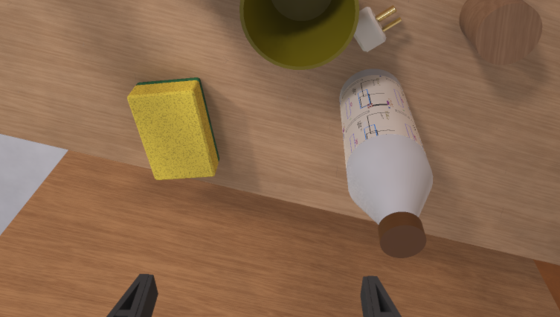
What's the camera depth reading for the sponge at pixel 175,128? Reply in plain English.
I'd say 0.466 m.
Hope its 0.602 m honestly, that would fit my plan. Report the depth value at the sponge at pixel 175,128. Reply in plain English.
It's 0.466 m away.
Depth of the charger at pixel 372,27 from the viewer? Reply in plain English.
The charger at pixel 372,27 sits about 0.395 m away.
